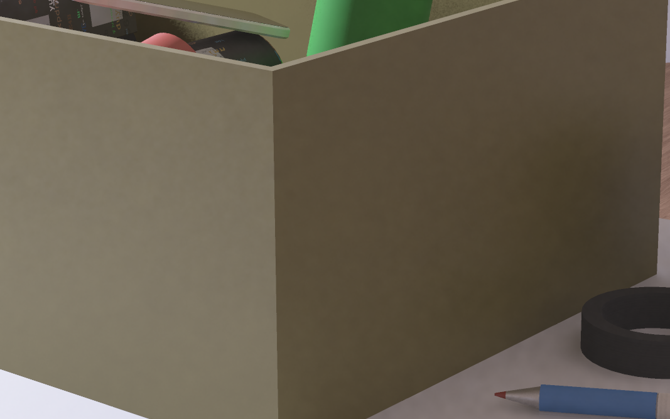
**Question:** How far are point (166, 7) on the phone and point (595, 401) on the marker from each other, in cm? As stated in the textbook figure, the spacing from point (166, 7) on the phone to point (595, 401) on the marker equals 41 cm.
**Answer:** 41

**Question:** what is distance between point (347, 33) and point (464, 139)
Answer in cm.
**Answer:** 18.1

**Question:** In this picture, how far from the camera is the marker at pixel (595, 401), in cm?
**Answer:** 120.3

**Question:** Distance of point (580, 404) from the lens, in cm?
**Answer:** 120.4

